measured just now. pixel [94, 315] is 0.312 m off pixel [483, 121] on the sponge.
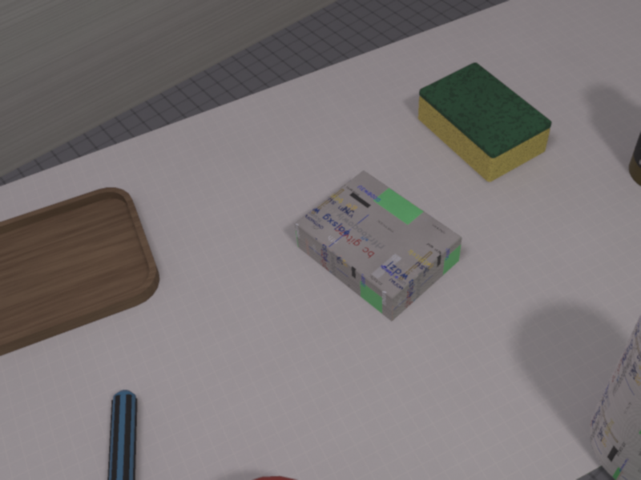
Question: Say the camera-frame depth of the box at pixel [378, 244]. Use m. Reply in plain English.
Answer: It's 0.515 m away.

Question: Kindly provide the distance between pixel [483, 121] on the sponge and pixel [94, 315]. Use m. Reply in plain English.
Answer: It comes to 0.312 m.

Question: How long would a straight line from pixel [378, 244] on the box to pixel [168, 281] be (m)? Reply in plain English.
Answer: It comes to 0.15 m.

